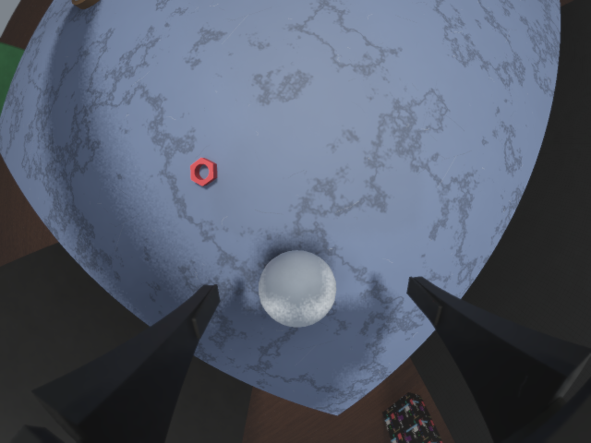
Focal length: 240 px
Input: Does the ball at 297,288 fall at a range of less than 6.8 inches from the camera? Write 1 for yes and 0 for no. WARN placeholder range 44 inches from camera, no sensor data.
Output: 1
